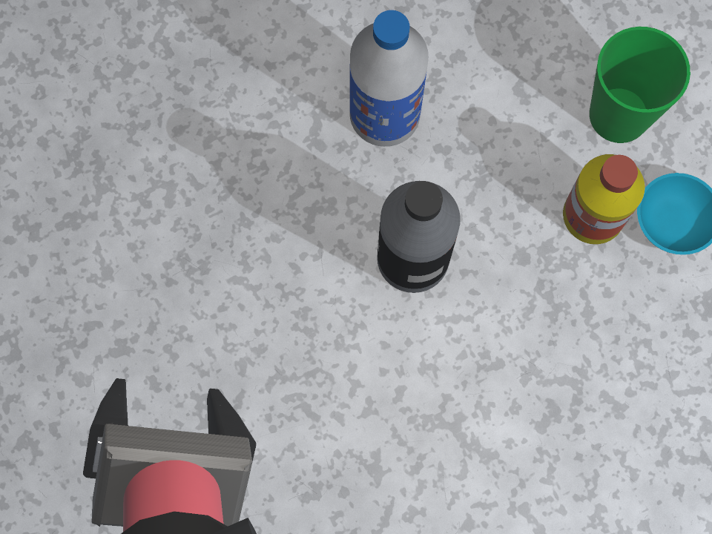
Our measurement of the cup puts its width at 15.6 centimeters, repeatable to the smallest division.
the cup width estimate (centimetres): 15.6
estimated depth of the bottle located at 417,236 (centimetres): 146.4
